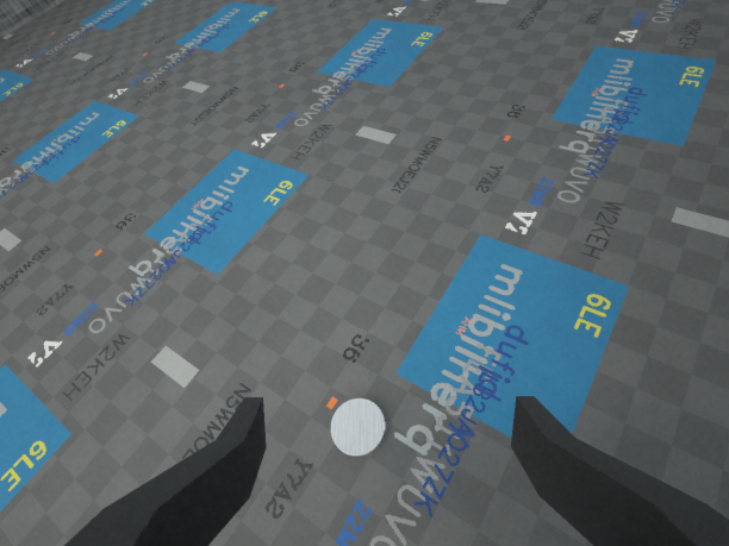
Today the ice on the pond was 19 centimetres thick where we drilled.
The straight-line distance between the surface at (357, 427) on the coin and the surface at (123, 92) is 35.9 centimetres.
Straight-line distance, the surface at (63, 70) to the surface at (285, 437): 44.5 centimetres.
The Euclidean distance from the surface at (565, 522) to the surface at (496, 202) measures 14.2 centimetres.
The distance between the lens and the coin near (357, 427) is 15.8 centimetres.
